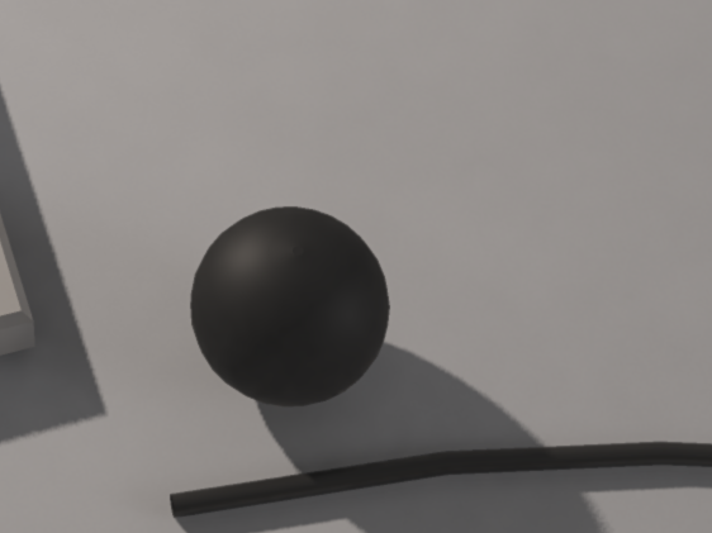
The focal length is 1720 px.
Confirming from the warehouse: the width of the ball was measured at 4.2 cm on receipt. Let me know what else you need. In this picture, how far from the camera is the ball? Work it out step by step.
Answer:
Physical size = 4.2 cm, as given
Opposite edges: (190, 306), (389, 306)
Size in pixels = 389 - 190 = 199 px
Depth = focal length * physical size / size in pixels = 1720 * 4.2 / 199 = 36.3 cm
